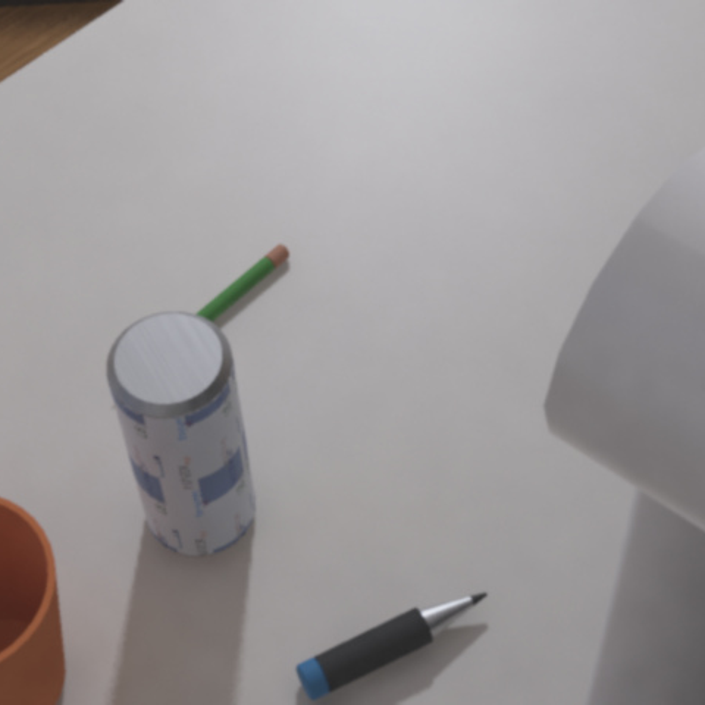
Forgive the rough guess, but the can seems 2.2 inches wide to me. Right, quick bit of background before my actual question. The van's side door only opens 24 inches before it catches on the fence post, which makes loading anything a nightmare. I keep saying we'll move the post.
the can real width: 2 inches
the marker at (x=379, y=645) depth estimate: 29.5 inches
